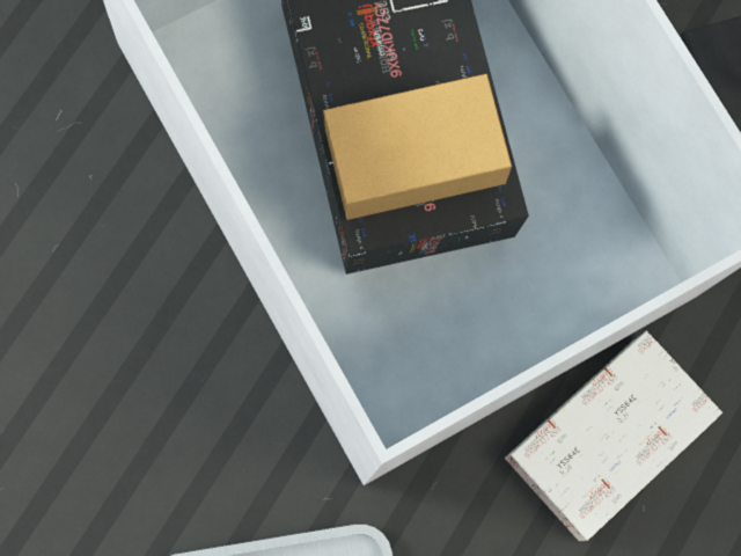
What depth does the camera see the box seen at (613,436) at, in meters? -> Around 0.99 m
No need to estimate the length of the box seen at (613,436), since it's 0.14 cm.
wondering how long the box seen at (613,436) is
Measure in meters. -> 0.14 cm can't be right. It looks like about 0.14 m.
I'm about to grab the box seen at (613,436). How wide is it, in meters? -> Around 0.08 m
